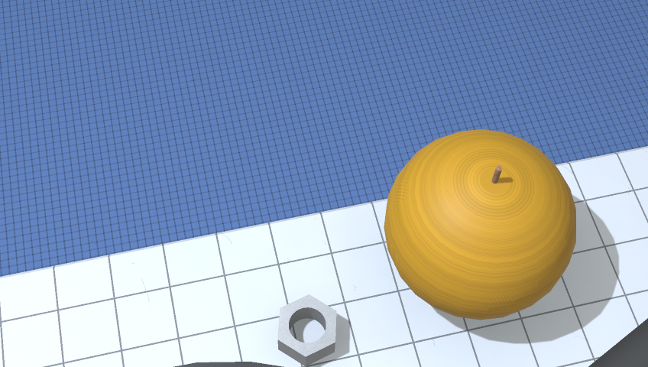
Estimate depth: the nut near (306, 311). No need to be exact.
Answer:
approx. 42 cm
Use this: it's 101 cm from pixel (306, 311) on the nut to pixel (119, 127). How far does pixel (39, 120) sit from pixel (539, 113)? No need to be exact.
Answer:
approx. 75 cm
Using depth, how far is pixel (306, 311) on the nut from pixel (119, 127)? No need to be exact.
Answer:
101 cm
